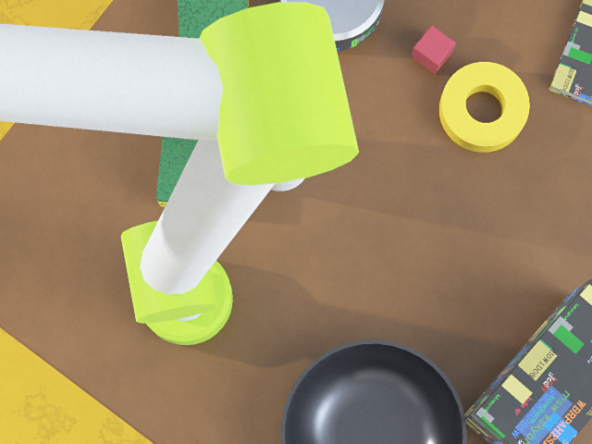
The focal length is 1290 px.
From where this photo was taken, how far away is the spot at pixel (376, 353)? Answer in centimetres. 98.9 cm
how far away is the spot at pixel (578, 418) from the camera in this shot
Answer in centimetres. 92.6 cm
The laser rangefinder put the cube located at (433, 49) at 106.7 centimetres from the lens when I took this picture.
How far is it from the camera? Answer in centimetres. 106.7 cm
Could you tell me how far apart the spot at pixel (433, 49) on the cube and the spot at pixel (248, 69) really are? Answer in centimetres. 56.5 cm
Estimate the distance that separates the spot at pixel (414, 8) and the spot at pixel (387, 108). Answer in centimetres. 9.1 cm
